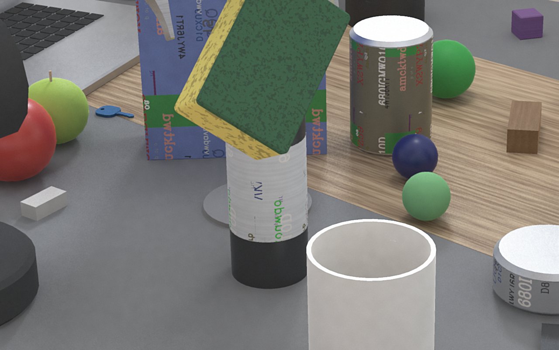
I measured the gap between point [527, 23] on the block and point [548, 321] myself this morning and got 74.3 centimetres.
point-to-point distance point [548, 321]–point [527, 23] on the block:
74.3 centimetres.
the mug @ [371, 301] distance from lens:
126.1 centimetres.
